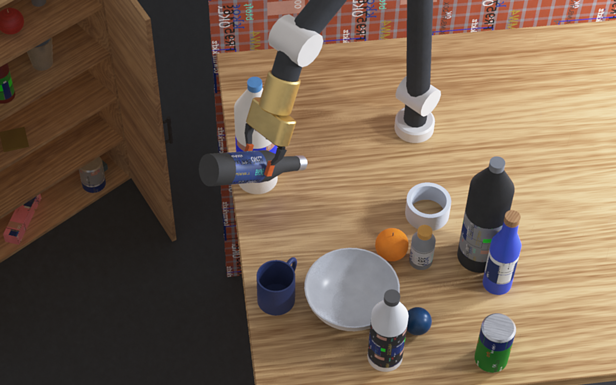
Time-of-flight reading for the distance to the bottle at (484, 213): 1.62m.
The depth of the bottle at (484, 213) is 1.62m.
